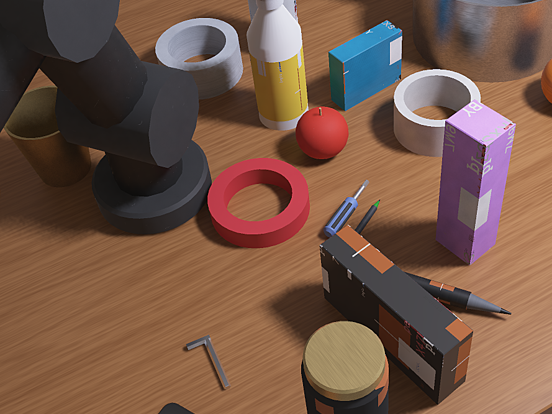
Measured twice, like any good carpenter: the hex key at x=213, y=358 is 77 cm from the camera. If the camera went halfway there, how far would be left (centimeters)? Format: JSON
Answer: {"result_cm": 38.5}
